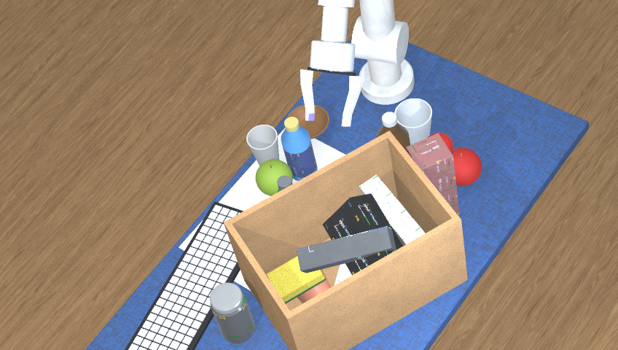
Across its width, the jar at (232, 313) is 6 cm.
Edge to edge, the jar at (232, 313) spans 6 cm.
